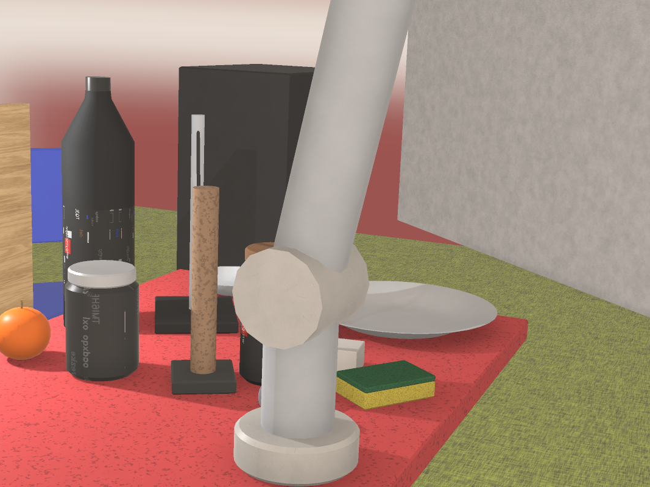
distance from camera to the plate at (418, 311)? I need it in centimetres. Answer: 140.6 cm.
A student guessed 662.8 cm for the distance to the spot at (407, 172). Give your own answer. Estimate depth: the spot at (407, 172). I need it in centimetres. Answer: 651.7 cm.
